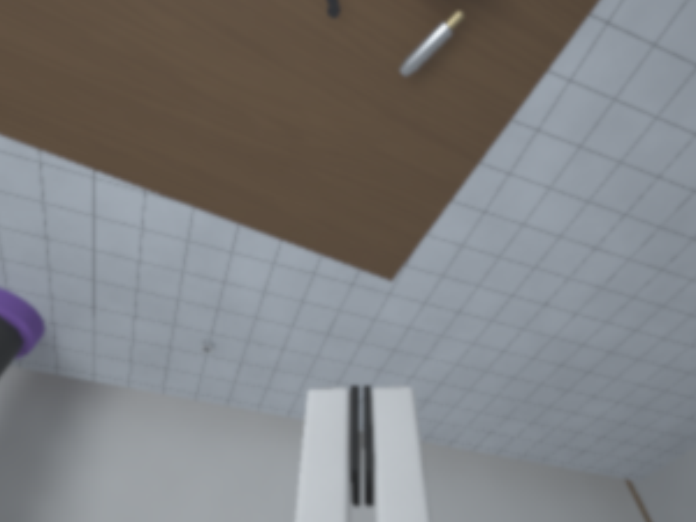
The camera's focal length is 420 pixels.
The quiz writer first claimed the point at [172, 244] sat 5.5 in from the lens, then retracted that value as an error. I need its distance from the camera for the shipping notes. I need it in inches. Roughly 14.5 in.
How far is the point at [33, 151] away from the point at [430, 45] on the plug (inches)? Roughly 11.7 in.
